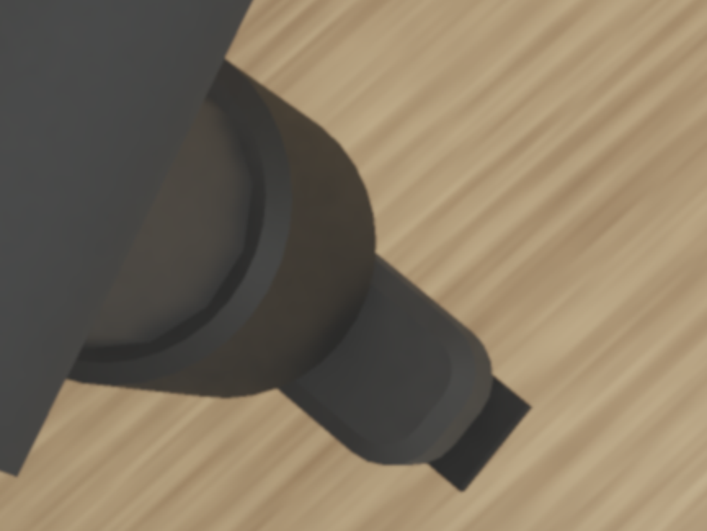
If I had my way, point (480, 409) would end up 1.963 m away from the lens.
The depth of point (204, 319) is 0.314 m.
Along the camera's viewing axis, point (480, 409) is 0.401 m out.
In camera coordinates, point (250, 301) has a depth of 0.315 m.
